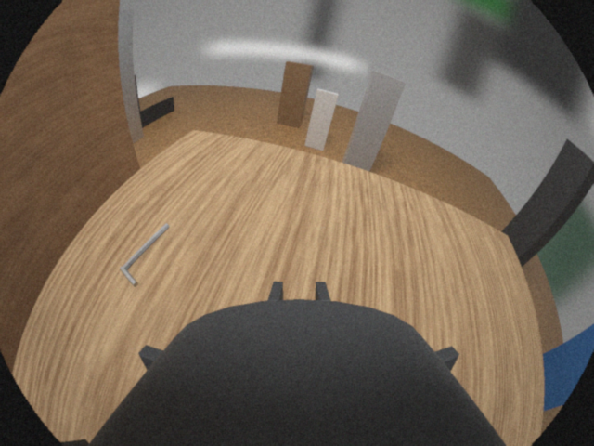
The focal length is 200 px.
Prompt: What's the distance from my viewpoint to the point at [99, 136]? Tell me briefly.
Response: Estimated at 30.3cm.

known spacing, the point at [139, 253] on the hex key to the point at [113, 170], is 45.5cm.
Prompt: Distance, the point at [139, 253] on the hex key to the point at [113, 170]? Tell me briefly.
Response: From what you told me, 45.5cm.

